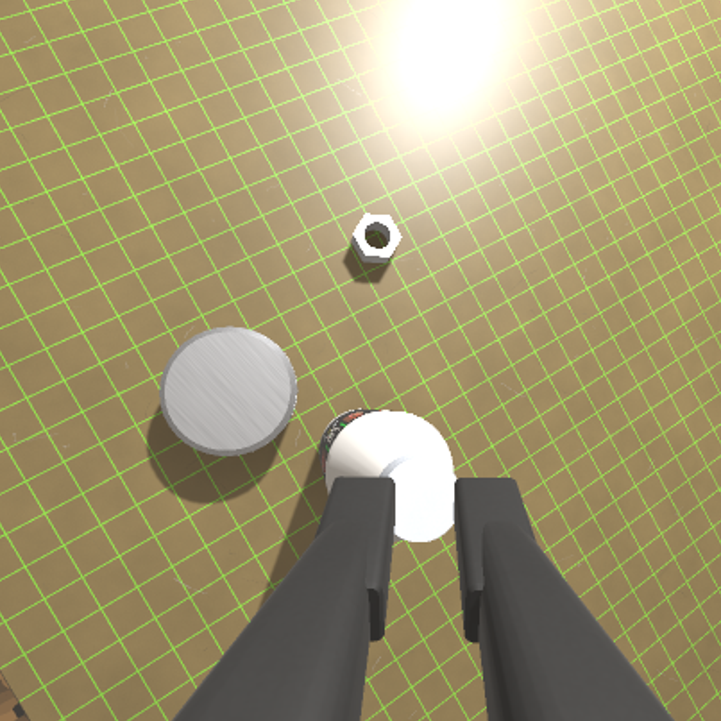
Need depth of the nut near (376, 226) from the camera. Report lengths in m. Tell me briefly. Around 0.367 meters.
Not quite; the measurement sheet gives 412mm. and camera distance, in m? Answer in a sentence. You said it's 0.412 meters.
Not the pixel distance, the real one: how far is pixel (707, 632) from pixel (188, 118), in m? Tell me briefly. 0.669 meters
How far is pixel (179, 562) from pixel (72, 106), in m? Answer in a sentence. It comes to 0.367 meters.
